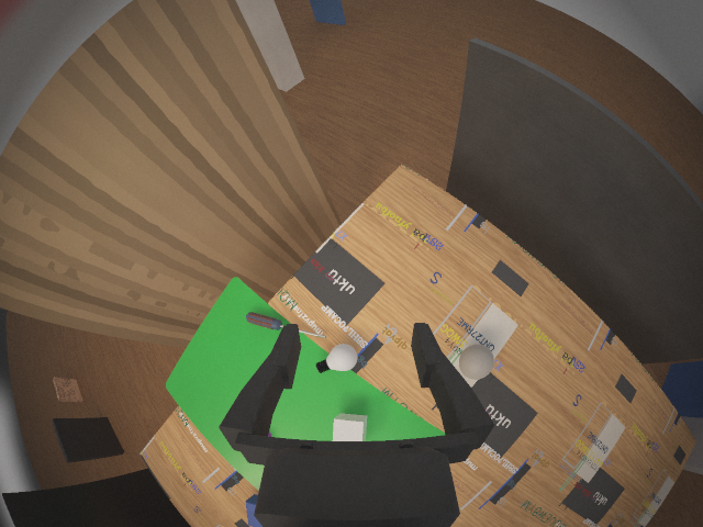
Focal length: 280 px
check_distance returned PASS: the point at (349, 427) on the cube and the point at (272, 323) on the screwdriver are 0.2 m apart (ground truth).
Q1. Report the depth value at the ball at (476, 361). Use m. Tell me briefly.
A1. The depth at the ball at (476, 361) is 0.32 m.

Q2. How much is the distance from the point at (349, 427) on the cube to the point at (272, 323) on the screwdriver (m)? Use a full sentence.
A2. A straight line from the point at (349, 427) on the cube to the point at (272, 323) on the screwdriver would be 0.2 m long.

